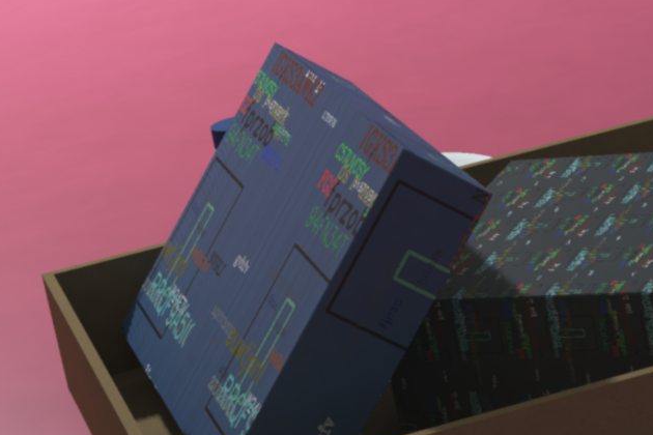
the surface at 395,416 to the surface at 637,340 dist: 0.6 feet
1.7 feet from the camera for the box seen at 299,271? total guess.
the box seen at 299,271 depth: 4.5 feet
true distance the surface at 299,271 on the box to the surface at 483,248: 0.5 feet
